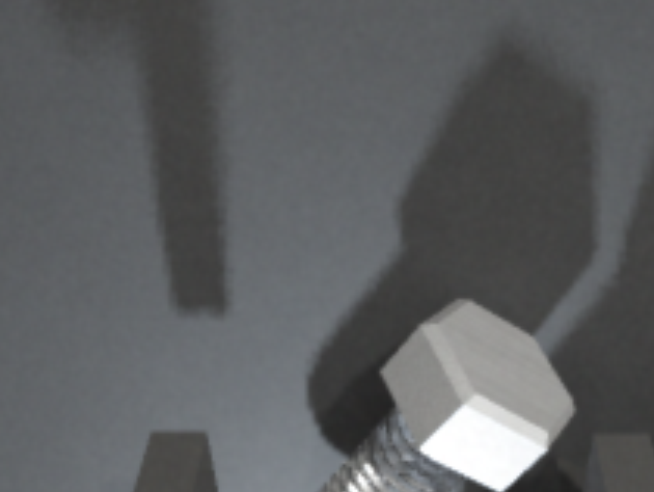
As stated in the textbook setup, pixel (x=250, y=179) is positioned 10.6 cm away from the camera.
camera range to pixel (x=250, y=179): 10.6 cm.
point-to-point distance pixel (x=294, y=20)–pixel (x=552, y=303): 4.6 cm.
